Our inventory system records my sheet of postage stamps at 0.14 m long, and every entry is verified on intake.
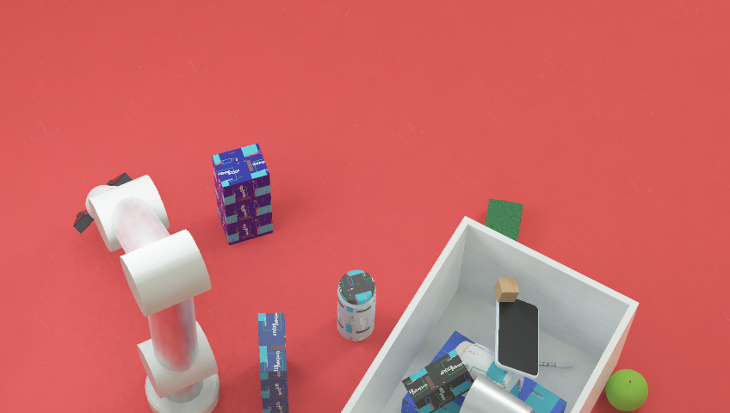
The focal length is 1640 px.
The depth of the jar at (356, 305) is 2.6 m.
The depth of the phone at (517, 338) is 2.5 m.
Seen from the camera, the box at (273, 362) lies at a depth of 2.5 m.
